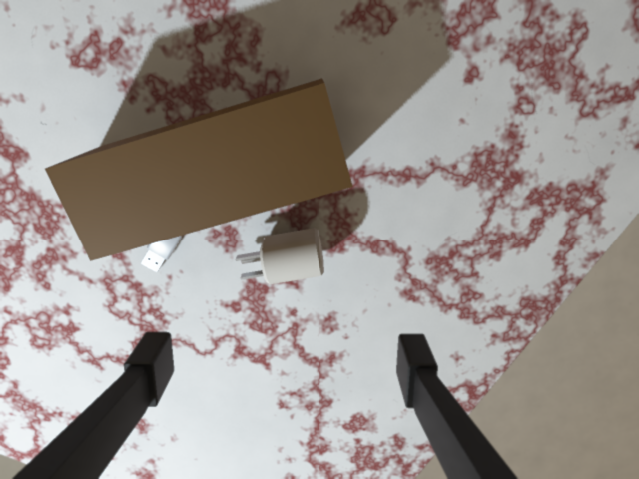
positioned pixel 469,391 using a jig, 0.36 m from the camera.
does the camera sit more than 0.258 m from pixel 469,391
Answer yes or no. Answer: yes
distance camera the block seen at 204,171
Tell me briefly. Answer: Seen from the camera, the block seen at 204,171 lies at a depth of 0.236 m.
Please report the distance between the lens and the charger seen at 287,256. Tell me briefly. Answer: The charger seen at 287,256 has a depth from the camera of 0.282 m.
